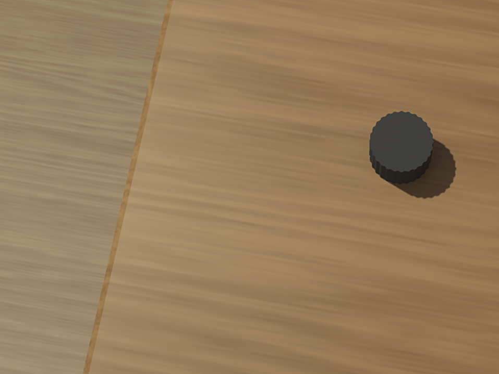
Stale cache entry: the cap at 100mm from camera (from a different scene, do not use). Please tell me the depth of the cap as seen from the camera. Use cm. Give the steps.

True size ≈ 1.7 cm
Edges: (370, 144), (431, 150)
Apparent size = √((431 − 370)² + (150 − 144)²) = 61 px
Focal length ≈ 1650 px
Distance = focal length × true size / apparent size = 1650 × 1.7 / 61 = 46.0 cm
